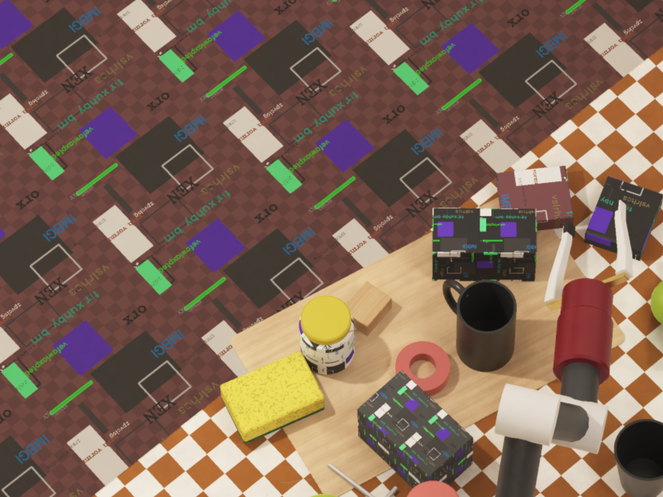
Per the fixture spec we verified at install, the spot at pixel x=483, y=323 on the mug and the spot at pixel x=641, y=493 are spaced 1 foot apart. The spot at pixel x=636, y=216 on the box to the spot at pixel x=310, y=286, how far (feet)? 3.6 feet
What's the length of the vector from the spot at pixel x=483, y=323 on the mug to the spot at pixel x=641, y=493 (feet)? 1 foot
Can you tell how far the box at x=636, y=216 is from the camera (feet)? 14.3 feet
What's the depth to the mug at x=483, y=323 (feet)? 14.2 feet
